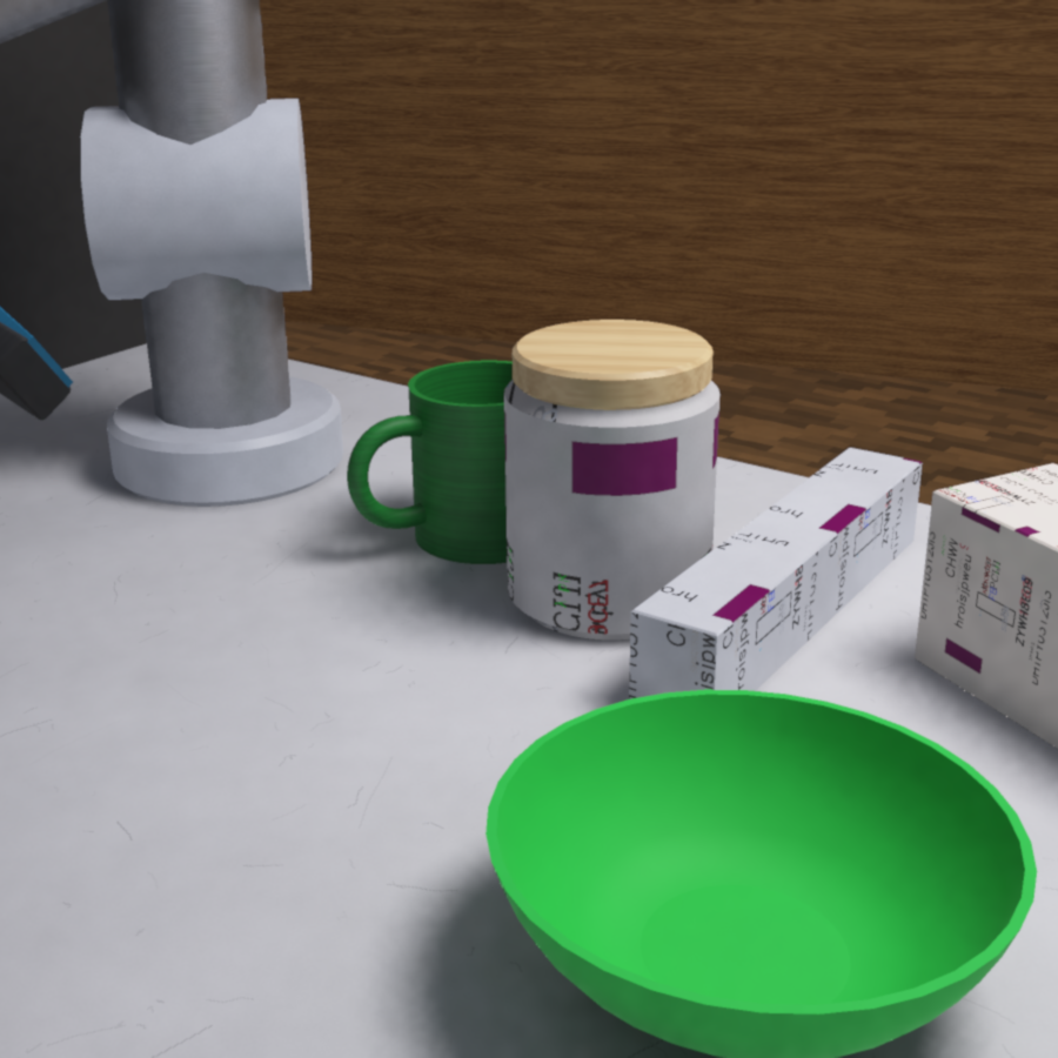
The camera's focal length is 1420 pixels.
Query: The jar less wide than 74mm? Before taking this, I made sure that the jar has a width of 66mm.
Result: yes
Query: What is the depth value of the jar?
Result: 429mm
